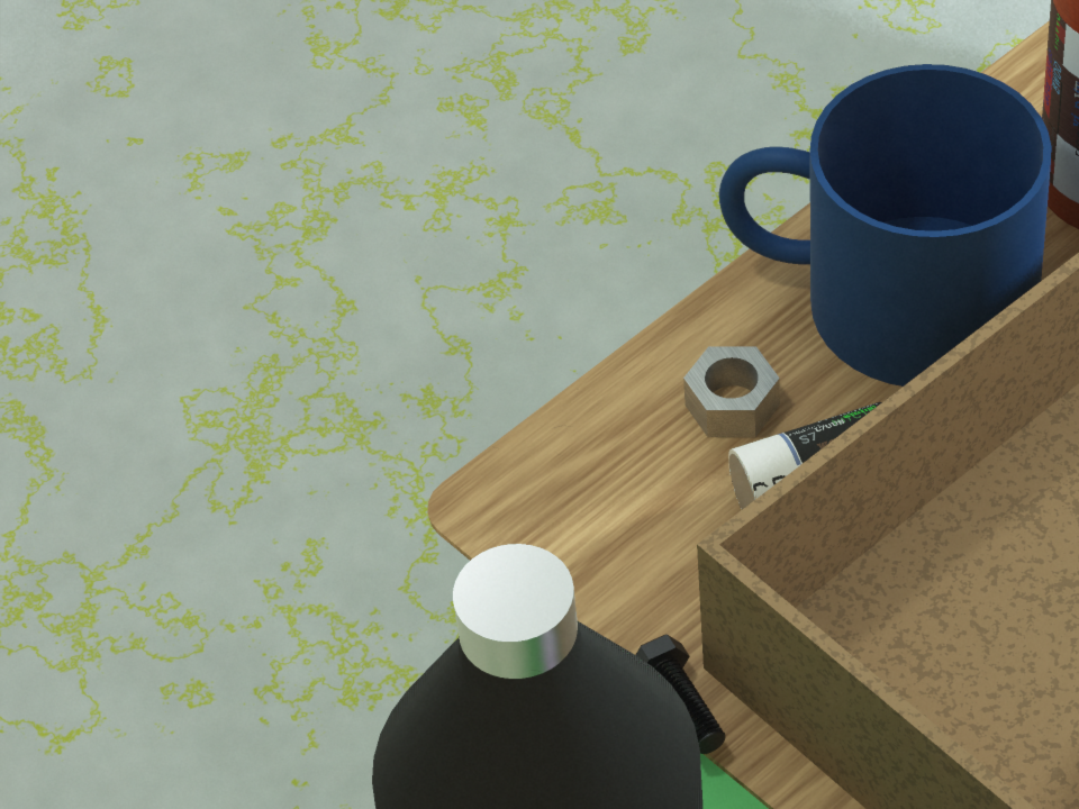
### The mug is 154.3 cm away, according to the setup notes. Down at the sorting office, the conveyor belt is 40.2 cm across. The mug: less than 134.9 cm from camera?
No

